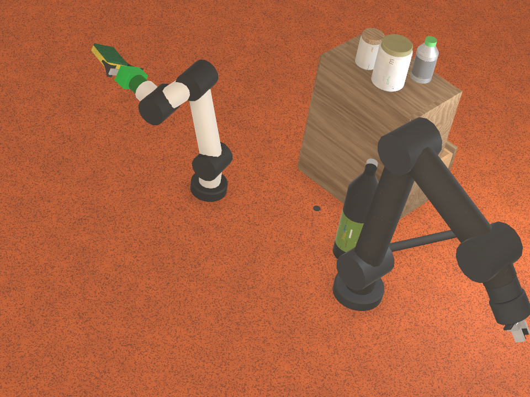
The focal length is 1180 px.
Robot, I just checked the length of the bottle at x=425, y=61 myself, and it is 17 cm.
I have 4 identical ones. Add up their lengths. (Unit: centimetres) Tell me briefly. That comes to 68 cm.
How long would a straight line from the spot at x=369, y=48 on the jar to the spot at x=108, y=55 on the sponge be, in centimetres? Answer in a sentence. Measured point to point, the spot at x=369, y=48 on the jar and the spot at x=108, y=55 on the sponge are 94 cm apart.
